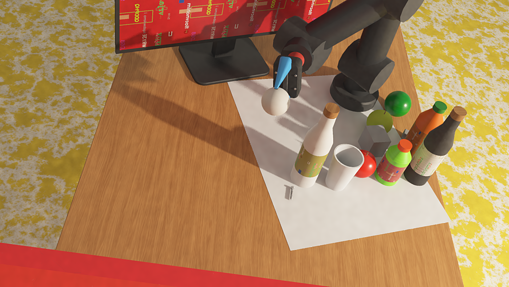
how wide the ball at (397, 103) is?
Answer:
2.7 inches
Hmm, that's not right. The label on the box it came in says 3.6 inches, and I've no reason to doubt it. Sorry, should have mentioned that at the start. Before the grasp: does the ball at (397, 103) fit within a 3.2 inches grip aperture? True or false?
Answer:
false
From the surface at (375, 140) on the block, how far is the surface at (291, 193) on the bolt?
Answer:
13.5 inches
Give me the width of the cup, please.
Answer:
3.2 inches
